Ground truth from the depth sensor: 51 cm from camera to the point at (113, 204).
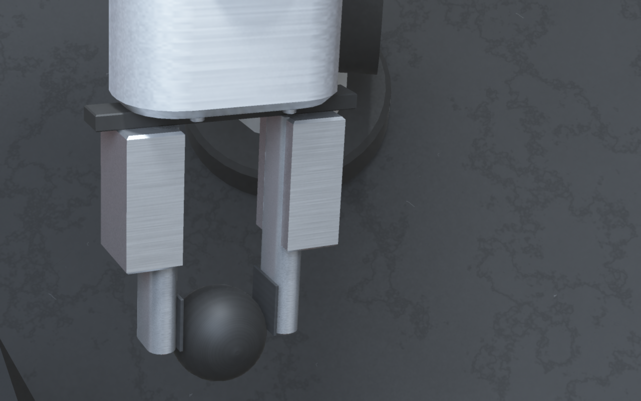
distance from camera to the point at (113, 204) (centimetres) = 51
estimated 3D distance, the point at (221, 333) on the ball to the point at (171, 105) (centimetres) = 9.8
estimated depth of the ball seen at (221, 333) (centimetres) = 53.1
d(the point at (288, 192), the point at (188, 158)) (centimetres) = 50.1
